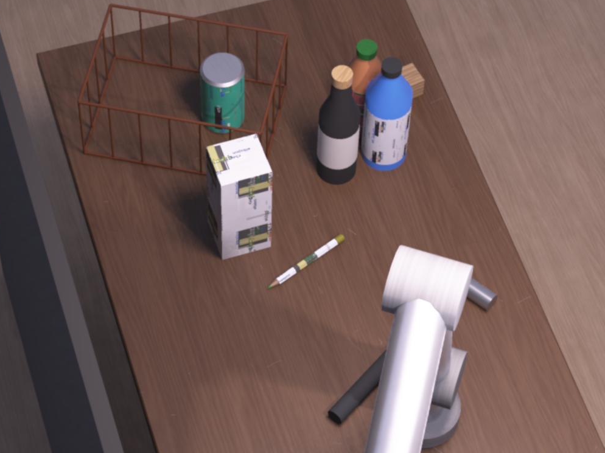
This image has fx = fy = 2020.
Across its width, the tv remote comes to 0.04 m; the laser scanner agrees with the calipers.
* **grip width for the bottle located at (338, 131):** 0.06 m
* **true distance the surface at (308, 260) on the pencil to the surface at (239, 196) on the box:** 0.17 m
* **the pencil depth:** 2.95 m
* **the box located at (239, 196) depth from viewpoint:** 2.84 m
